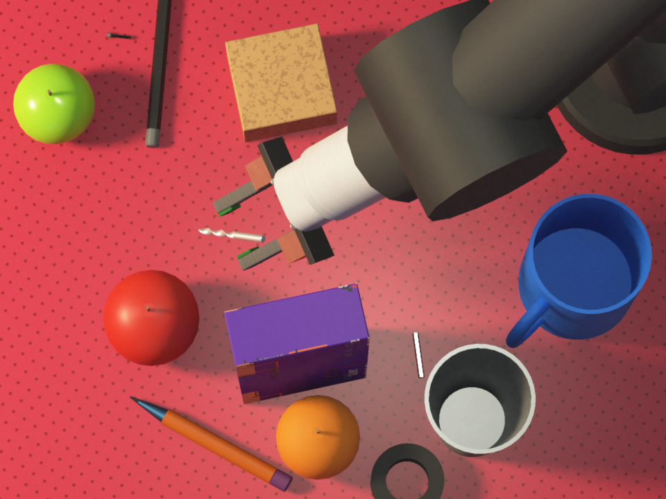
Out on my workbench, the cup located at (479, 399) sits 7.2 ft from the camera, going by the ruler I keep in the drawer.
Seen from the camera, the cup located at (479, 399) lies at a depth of 7.2 ft.
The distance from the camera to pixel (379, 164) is 6.4 ft.
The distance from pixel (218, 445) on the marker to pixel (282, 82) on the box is 1 ft.
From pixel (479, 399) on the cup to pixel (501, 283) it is 0.3 ft.
